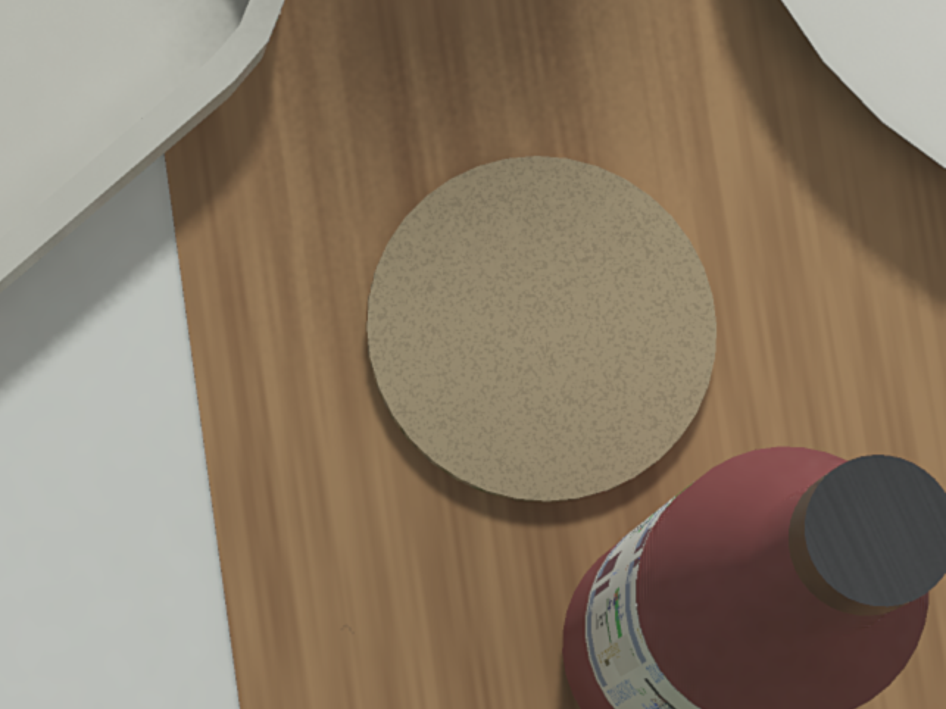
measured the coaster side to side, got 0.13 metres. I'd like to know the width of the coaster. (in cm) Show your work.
Physical span = 13.0 cm (as stated)
Answer: 13.0 cm
